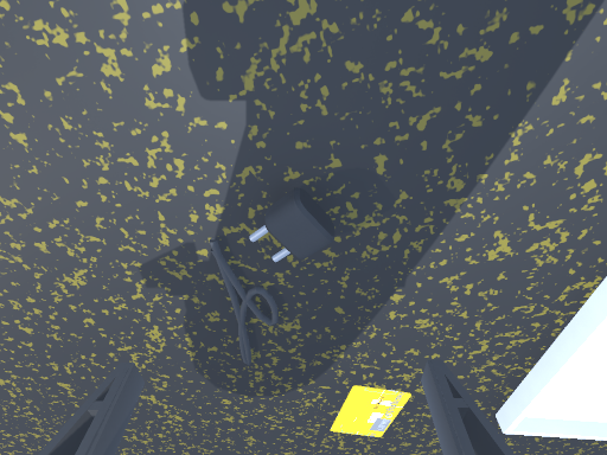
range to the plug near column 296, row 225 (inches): 6.6
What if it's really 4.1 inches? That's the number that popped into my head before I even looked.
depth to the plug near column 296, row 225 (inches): 6.6
